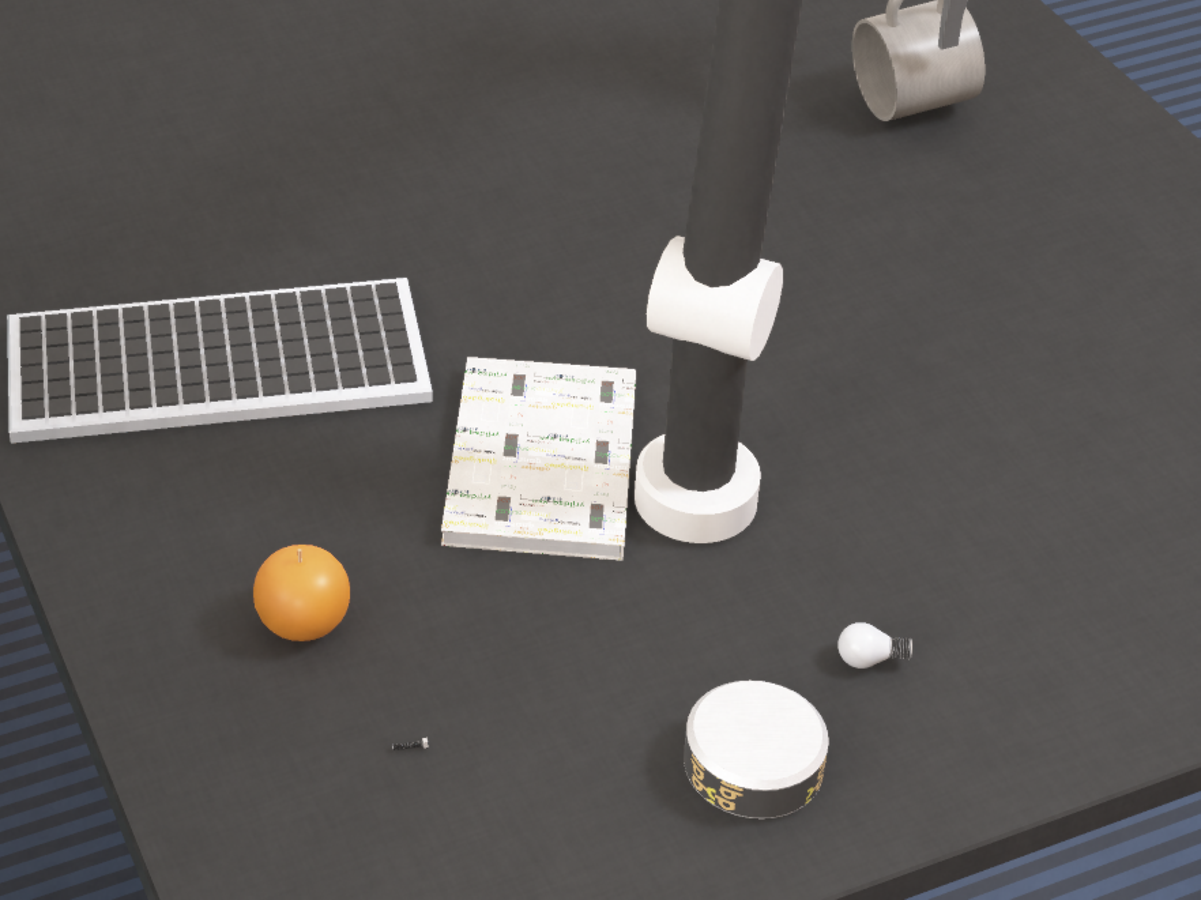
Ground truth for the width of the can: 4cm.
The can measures 4cm across.
